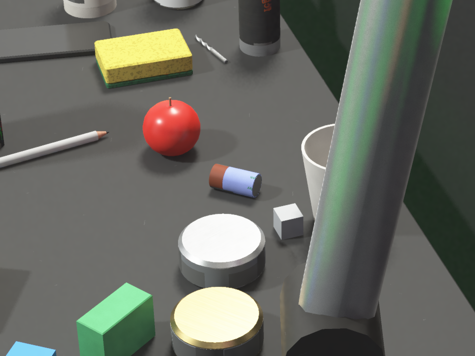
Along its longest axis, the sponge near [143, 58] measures 0.11 m.
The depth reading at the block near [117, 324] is 1.32 m.
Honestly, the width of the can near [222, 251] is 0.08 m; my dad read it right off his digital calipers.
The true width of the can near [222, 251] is 0.08 m.
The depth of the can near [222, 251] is 1.37 m.
